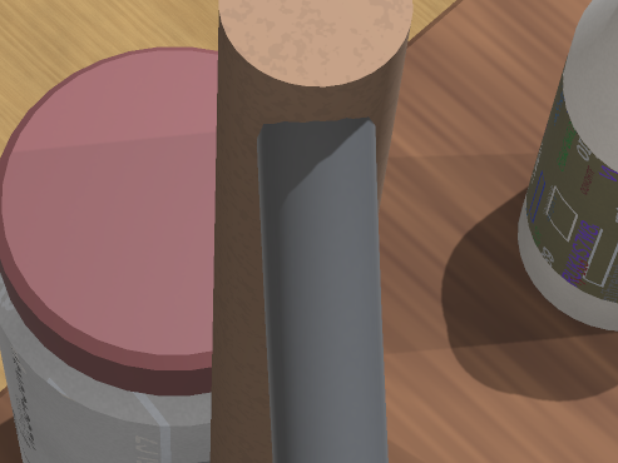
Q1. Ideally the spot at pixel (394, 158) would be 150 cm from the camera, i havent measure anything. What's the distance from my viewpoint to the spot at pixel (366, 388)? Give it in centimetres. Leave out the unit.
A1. 18.7

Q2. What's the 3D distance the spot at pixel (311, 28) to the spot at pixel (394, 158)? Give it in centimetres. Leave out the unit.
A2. 35.5

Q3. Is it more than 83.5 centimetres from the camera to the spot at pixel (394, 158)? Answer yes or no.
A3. no

